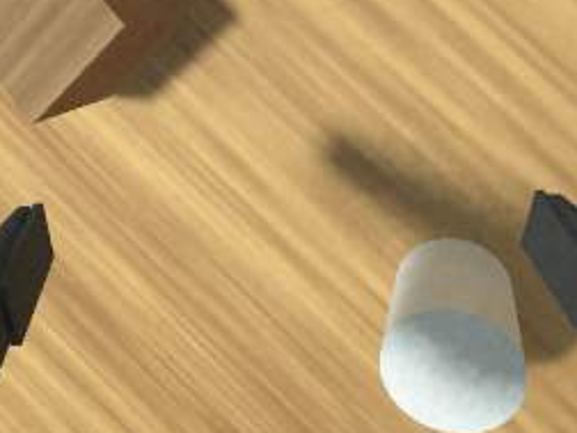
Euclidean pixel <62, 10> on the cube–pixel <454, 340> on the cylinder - 0.118 m.
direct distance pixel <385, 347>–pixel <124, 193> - 0.098 m.
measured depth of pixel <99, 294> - 0.214 m.
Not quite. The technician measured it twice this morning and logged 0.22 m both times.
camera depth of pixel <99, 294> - 0.22 m.
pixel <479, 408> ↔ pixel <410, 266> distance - 0.039 m.
